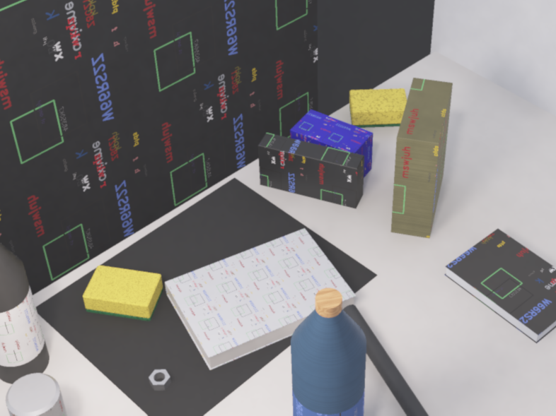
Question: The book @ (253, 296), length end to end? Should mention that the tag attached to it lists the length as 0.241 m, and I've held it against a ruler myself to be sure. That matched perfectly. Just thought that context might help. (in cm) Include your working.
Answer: Actual size ≈ 24.1 cm (given)
There's nothing to calculate: the length is 24.1 cm.
